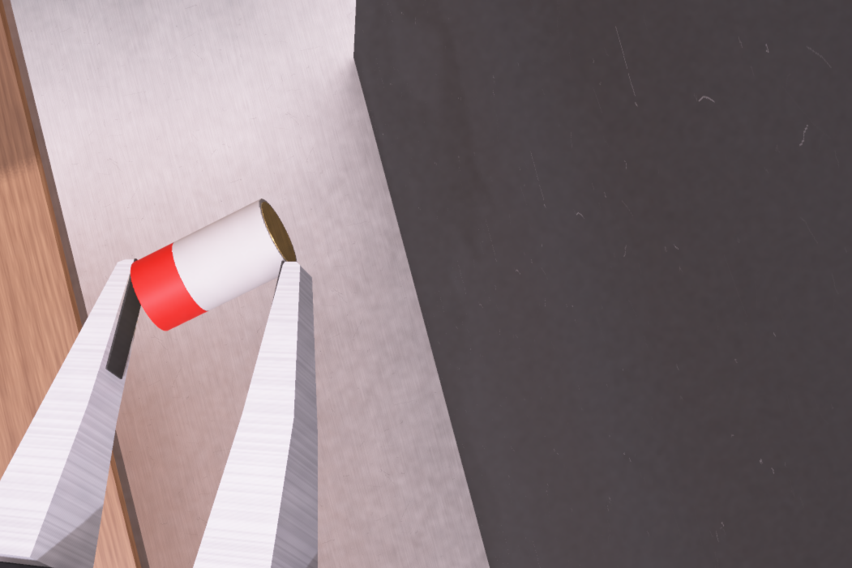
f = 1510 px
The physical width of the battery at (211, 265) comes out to 2.5 cm.
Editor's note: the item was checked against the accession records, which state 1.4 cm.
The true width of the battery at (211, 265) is 1.4 cm.
